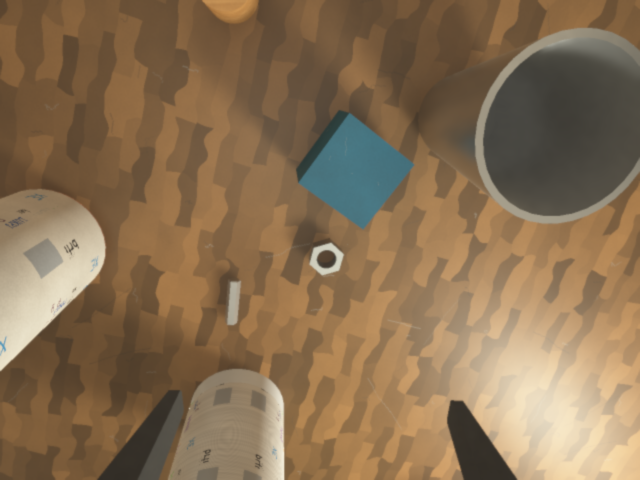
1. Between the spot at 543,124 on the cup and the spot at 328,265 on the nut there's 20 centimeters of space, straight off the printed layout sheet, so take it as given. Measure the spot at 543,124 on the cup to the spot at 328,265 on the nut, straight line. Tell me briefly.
Straight line: 20 centimeters.
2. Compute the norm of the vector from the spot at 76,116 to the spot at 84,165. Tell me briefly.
Straight line: 3.8 centimeters.
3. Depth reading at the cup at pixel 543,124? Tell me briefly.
Depth: 30.8 centimeters.
